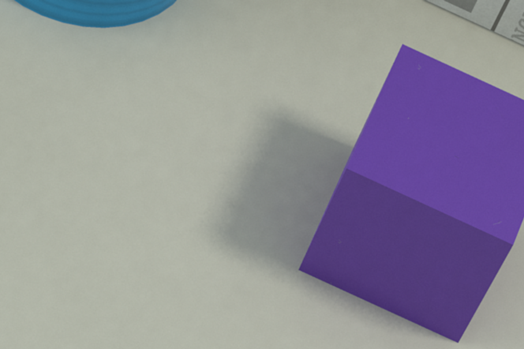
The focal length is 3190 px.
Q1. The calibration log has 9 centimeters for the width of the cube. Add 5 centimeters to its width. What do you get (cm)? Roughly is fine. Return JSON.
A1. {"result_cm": 14}

